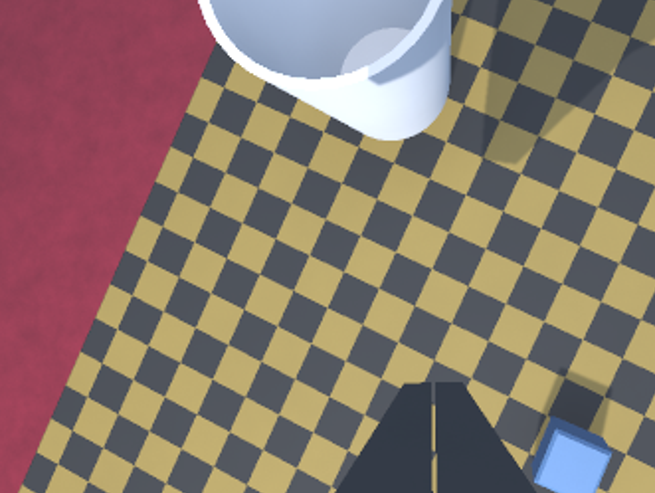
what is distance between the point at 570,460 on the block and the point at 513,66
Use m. 0.166m
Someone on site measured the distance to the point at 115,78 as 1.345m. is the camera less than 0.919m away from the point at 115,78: no
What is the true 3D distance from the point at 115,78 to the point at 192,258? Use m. I get 1.215m.
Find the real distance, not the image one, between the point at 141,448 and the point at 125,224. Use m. It comes to 1.109m.
